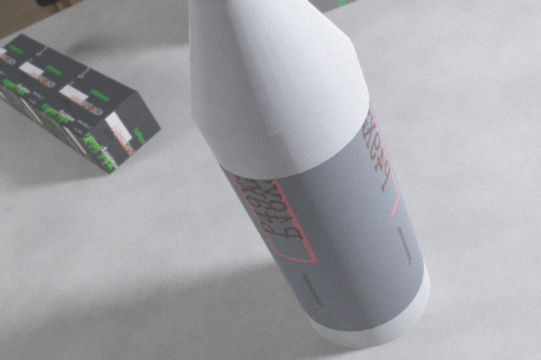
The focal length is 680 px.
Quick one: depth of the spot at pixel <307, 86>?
21.2 centimeters from the camera.

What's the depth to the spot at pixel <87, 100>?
Looks like 46.4 centimeters.

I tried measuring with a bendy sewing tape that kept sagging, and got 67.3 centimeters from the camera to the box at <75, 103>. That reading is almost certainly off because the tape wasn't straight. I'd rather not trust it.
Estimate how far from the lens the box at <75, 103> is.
That's 46.7 centimeters.

